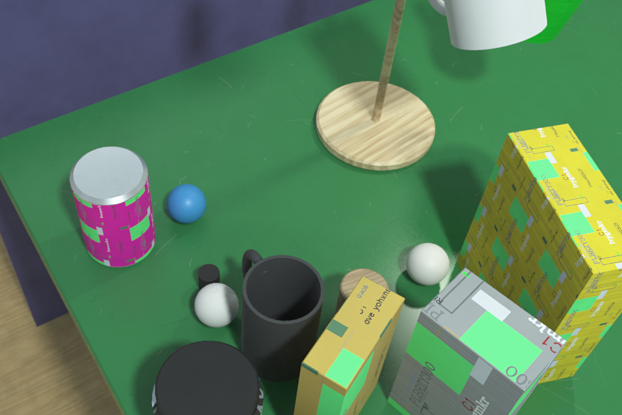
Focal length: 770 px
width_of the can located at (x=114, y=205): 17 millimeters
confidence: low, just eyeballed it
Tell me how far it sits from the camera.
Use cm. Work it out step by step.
True size ≈ 7.1 cm
Endpoints: (78, 215), (150, 197)
Size in pixels = √((150 - 78)² + (215 - 197)²) = 74 px
Depth = focal length · true size / size in pixels = 770 · 7.1 / 74 = 73.9 cm
